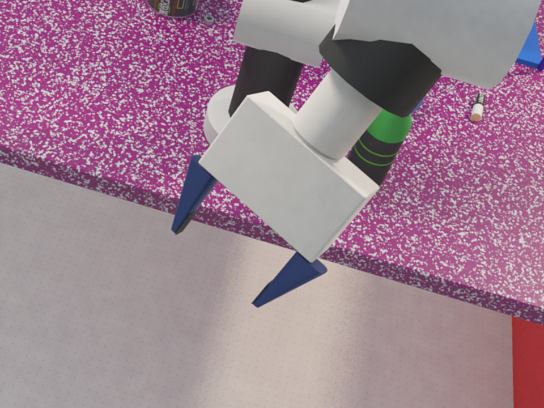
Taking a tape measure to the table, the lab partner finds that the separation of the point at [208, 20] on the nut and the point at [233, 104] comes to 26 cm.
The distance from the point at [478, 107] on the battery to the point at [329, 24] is 43 cm.
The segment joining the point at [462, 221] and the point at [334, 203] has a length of 64.5 cm.
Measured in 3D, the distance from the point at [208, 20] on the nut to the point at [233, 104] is 26 cm.
